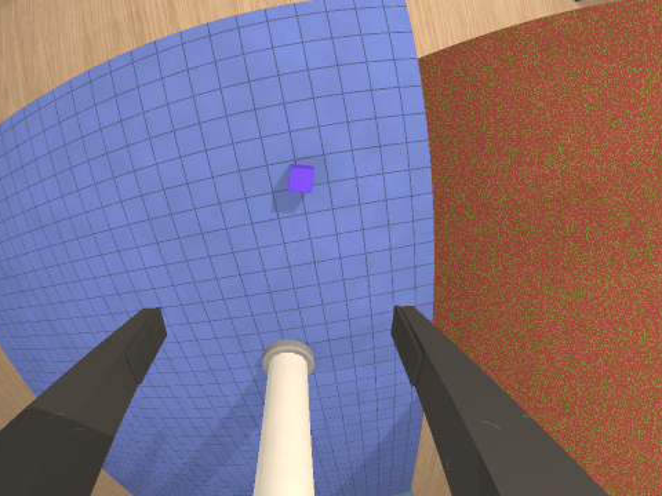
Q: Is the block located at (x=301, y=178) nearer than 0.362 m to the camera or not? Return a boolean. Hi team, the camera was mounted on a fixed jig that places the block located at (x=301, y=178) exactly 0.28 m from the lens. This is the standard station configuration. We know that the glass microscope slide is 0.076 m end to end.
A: True.
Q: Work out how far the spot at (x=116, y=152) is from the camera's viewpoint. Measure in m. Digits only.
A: 0.267
